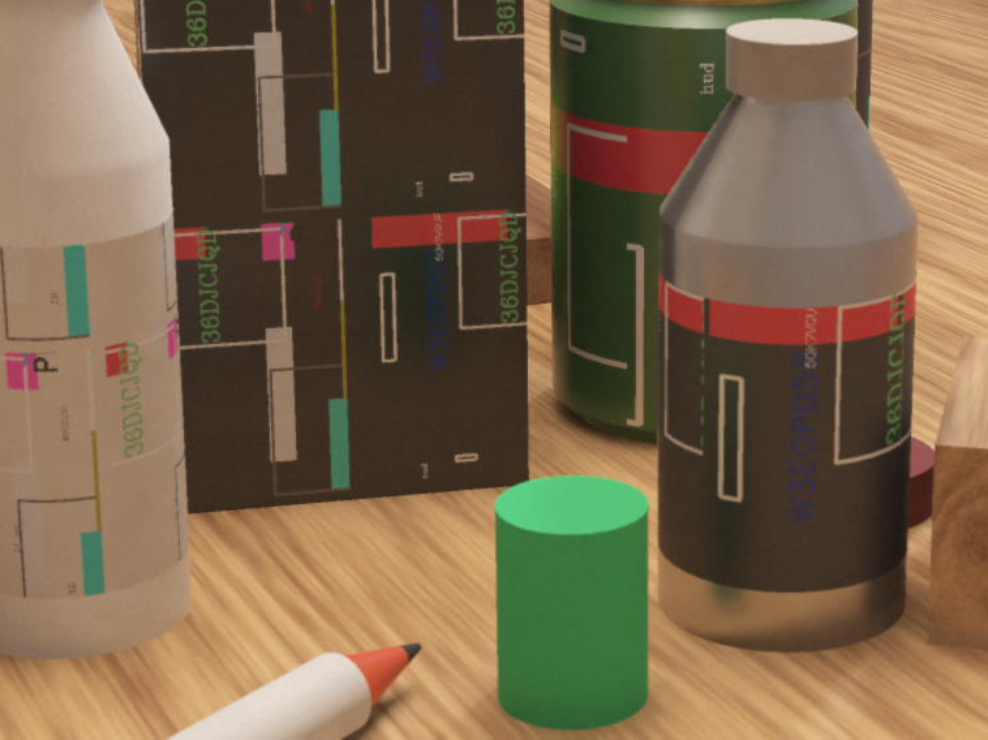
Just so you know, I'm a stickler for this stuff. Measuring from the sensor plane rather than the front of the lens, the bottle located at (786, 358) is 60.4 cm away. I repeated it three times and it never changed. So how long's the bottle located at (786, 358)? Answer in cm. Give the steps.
Distance from the camera ~ 60.4 cm (given)
Opposite edges: (779, 652), (793, 20)
Span in pixels = sqrt((793 - 779)**2 + (652 - 20)**2) = 632 px
Focal length ~ 2410 px
Physical span = distance from the camera * span in pixels / focal length = 60.4 * 632 / 2410 = 15.8 cm
